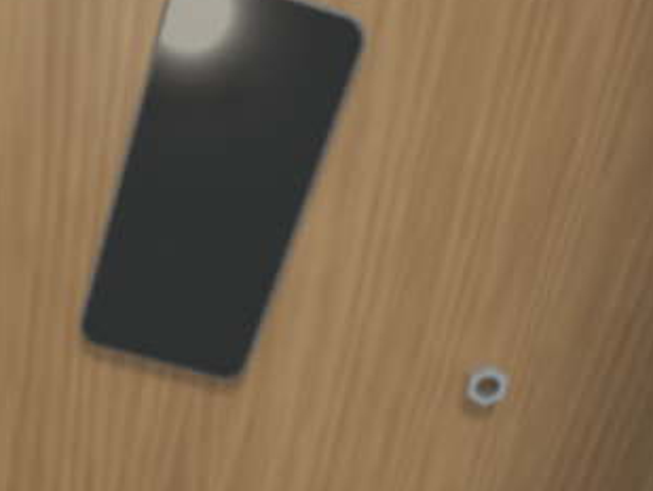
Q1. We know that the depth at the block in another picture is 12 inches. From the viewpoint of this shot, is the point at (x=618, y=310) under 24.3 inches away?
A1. Yes

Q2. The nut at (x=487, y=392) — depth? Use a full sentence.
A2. The camera sees the nut at (x=487, y=392) at a depth of 16.3 inches.

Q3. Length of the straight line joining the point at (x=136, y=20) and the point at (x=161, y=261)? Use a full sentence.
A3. The Euclidean distance from the point at (x=136, y=20) to the point at (x=161, y=261) measures 3.7 inches.

